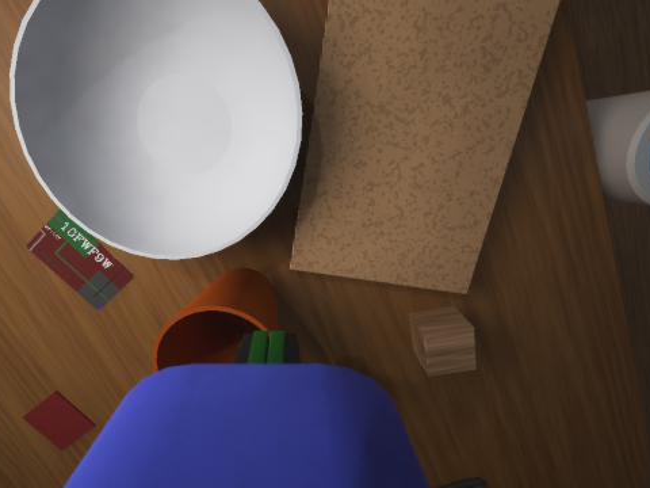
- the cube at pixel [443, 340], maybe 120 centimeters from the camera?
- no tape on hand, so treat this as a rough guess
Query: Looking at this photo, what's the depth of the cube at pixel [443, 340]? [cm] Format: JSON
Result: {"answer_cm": 28}
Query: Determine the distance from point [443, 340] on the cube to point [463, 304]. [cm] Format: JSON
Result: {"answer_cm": 5}
